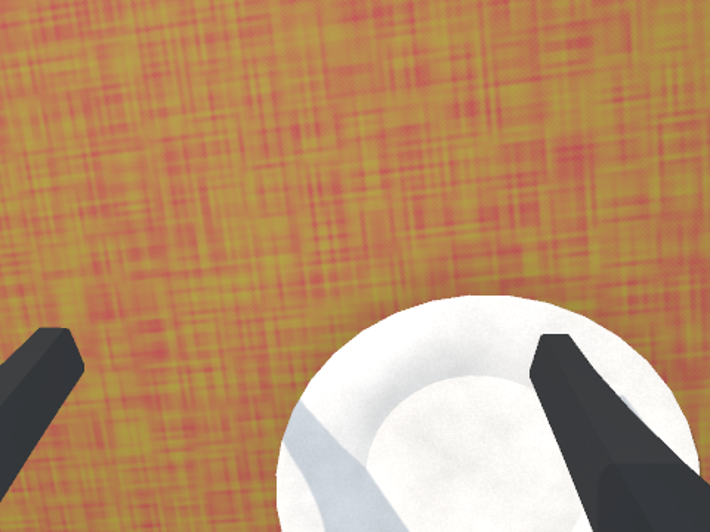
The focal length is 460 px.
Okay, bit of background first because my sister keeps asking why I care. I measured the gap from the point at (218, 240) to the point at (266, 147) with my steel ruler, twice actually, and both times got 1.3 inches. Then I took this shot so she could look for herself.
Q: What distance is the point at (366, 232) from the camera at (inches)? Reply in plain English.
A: The depth is 5.6 inches.
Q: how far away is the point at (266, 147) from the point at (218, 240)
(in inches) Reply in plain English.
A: It comes to 1.3 inches.
